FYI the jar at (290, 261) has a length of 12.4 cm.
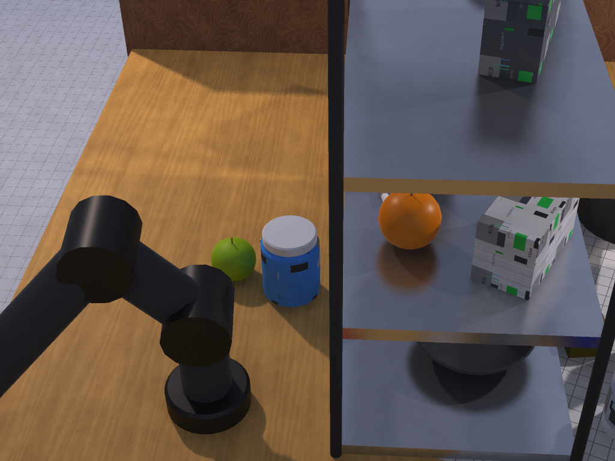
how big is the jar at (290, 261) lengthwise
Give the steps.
Actual size = 12.4 cm (given)
There's nothing to calculate: the length is 12.4 cm.
